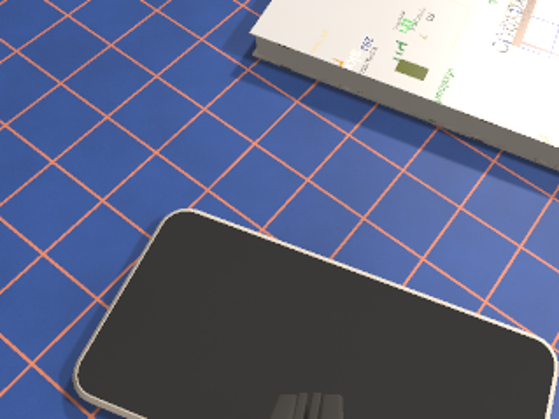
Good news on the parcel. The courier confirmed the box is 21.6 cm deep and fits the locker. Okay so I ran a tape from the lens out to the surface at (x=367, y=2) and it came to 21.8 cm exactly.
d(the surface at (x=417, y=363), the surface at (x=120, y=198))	10.7 cm
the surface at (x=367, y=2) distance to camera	21.8 cm
